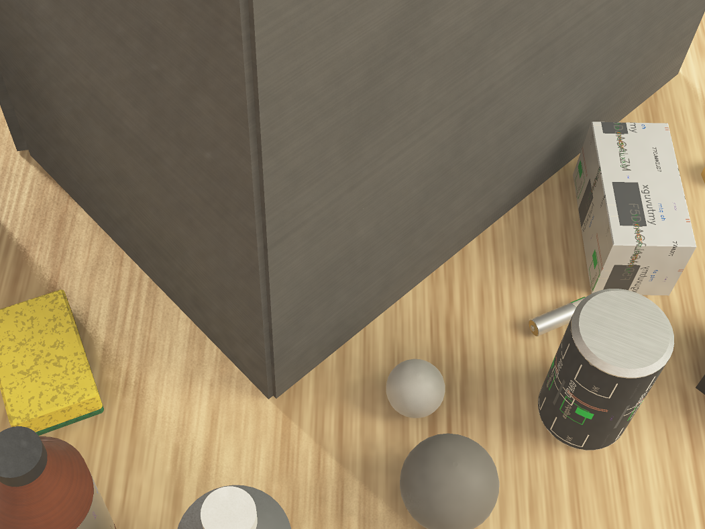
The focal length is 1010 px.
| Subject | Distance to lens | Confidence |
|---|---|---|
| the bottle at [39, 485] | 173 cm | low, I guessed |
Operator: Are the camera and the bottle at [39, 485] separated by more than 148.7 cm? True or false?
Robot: False
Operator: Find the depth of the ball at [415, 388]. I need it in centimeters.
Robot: The ball at [415, 388] sits about 71.2 cm away.
